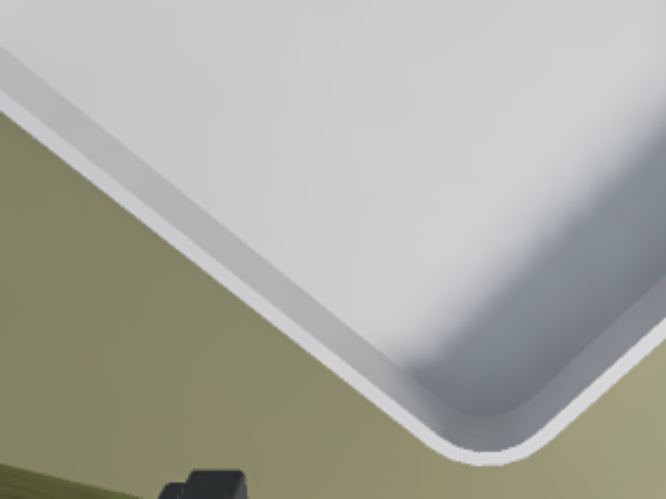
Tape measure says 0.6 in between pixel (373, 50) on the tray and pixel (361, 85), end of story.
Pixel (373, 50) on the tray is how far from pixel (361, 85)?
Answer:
0.6 in
